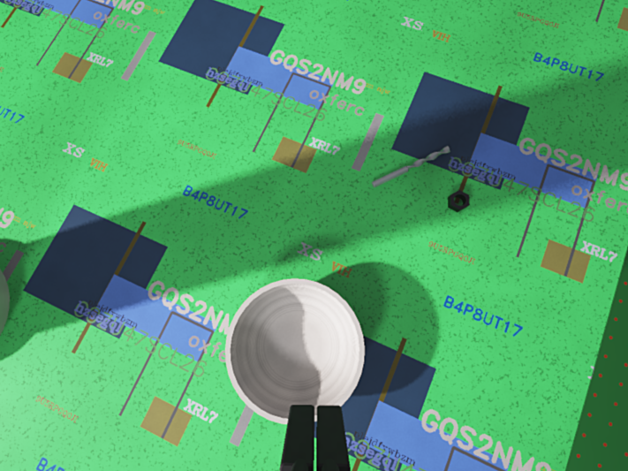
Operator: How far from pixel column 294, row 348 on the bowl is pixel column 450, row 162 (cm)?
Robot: Roughly 17.4 cm.
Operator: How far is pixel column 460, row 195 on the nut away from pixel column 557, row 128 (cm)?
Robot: Roughly 9.3 cm.
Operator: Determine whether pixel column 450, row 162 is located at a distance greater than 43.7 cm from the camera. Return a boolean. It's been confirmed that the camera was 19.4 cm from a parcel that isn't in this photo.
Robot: False.
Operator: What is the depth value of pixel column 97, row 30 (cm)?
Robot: Roughly 30 cm.
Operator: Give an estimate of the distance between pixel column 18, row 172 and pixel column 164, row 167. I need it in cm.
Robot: Roughly 11.8 cm.
